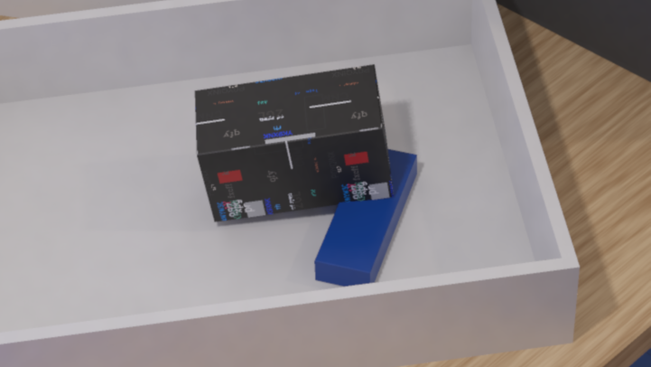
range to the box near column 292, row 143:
1.3 m.
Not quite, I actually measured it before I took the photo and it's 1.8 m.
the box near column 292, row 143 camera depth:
1.8 m.
